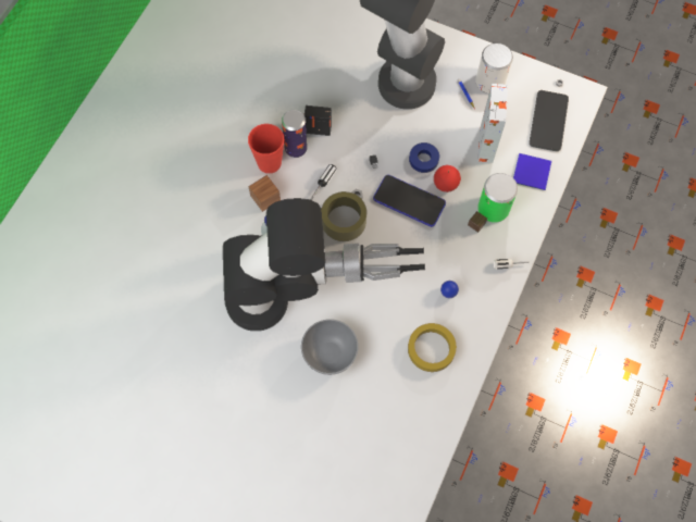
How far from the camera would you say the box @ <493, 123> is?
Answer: 6.6 ft or so.
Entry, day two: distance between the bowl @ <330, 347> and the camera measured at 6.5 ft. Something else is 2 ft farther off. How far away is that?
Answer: It works out to 8.5 ft.
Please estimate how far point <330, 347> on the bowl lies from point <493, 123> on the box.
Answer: Straight line: 2 ft.
